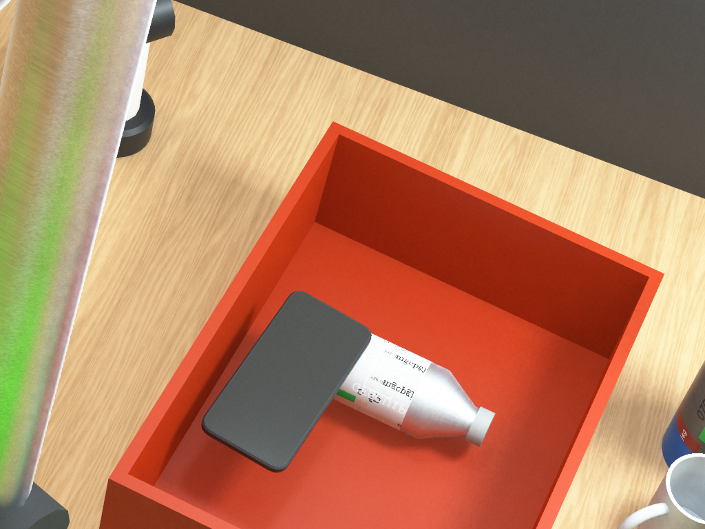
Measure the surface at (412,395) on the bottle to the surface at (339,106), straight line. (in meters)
0.36 metres
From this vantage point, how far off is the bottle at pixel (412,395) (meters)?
1.68 metres
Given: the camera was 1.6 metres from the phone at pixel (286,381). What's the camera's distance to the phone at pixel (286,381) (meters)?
1.6 metres
